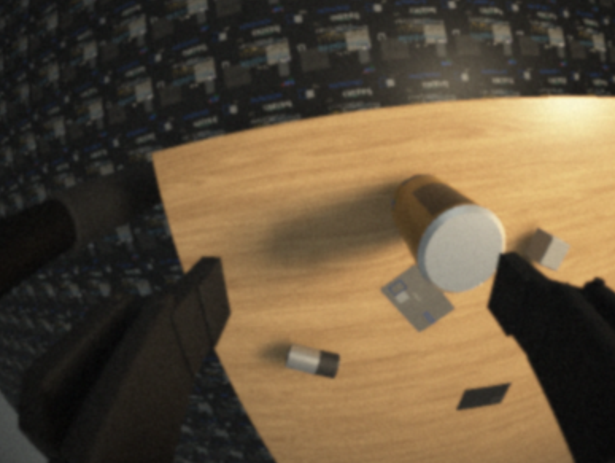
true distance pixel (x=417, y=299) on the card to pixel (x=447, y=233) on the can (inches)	7
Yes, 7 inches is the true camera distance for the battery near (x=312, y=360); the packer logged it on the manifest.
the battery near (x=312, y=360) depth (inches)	7
